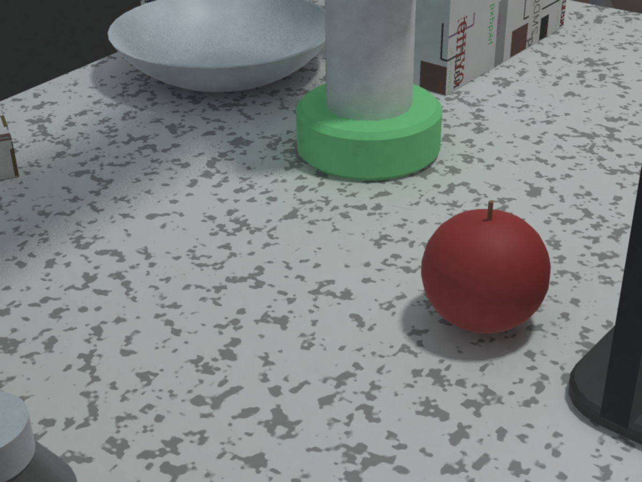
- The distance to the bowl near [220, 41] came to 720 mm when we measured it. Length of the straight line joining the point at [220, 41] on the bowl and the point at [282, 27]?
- Approximately 45 mm
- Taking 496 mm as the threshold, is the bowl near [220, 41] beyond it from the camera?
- Yep
